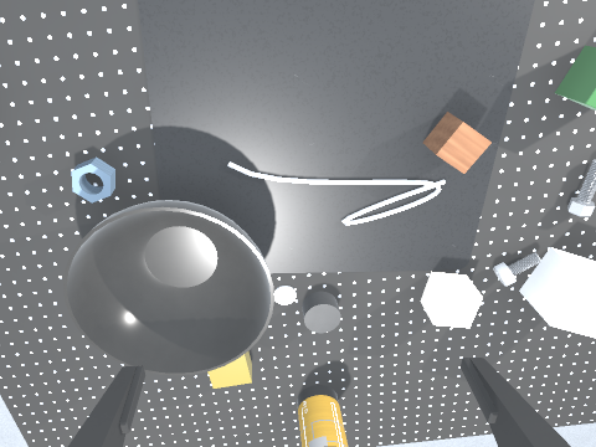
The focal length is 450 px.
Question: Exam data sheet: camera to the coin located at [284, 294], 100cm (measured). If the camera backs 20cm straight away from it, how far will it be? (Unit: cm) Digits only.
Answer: 120

